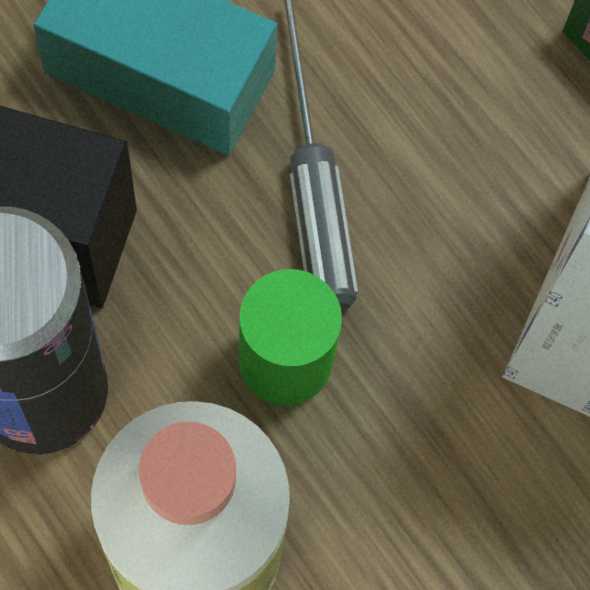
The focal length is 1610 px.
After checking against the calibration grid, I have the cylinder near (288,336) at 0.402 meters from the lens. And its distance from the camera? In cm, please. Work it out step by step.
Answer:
Depth = 40.2 cm (from the question)
Answer: 40.2 cm
